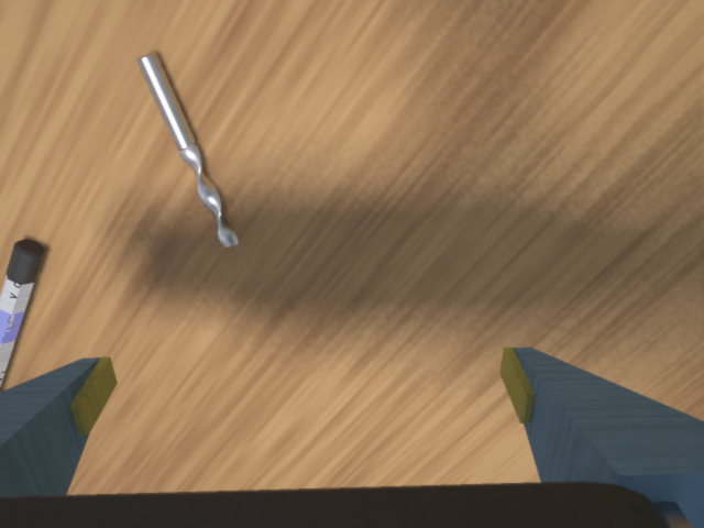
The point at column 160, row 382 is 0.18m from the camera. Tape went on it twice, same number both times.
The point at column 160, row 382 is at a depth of 0.18m.
